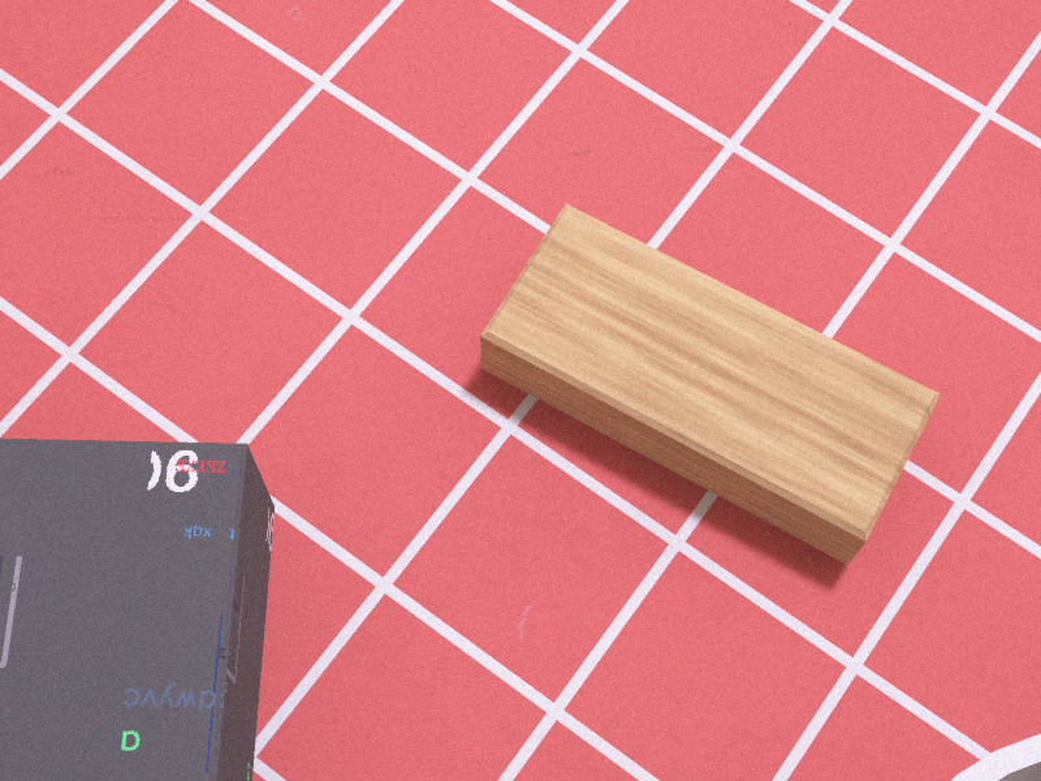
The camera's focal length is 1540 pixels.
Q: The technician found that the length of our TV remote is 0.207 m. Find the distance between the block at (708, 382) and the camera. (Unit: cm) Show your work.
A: Physical span ≈ 8.2 cm
Edges: (517, 277), (896, 480)
Apparent span = √((896 - 517)² + (480 - 277)²) = 430 px
Depth = focal length × physical span / apparent span = 1540 × 8.2 / 430 = 29.4 cm
